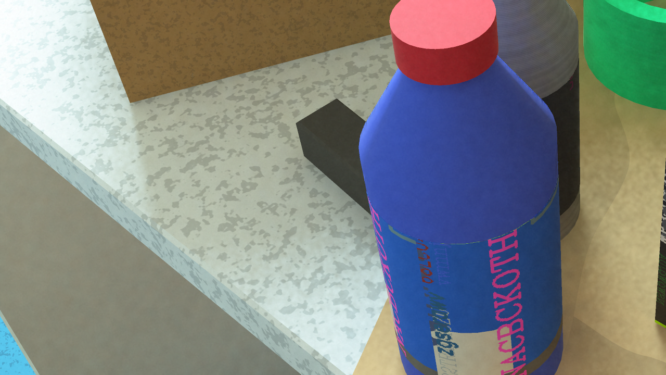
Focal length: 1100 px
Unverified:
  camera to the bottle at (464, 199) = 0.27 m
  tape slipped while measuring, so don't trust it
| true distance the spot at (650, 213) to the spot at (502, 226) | 0.143 m |
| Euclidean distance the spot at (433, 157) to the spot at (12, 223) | 0.746 m |
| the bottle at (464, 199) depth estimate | 0.321 m |
